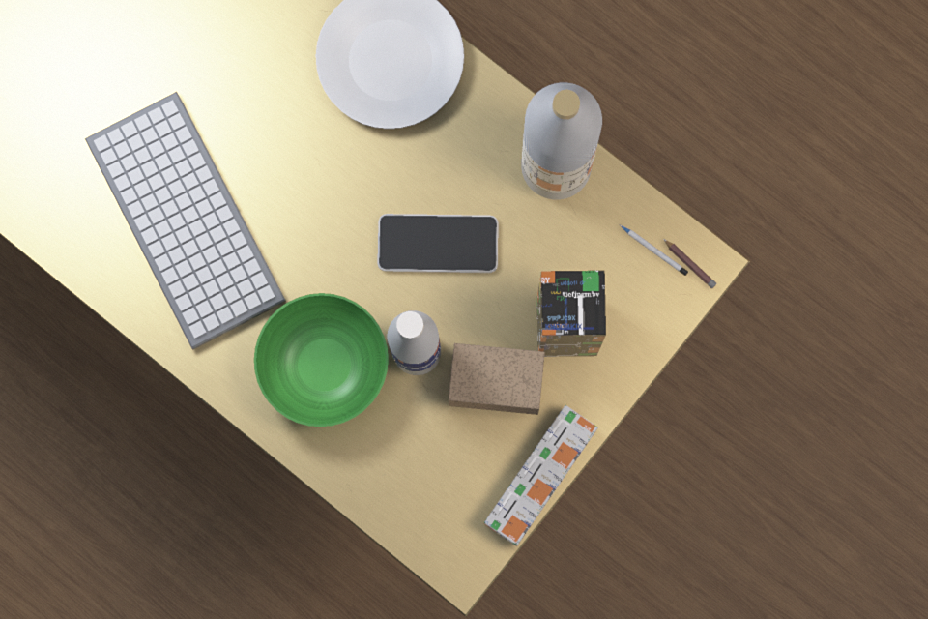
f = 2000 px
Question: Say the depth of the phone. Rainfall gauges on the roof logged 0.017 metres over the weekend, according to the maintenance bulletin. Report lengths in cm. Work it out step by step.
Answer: Real size ≈ 14.8 cm
Edges: (378, 242), (497, 244)
Apparent size = √((497 − 378)² + (244 − 242)²) = 119 px
Depth = focal length × real size ÷ apparent size = 2000 × 14.8 ÷ 119 = 248.7 cm
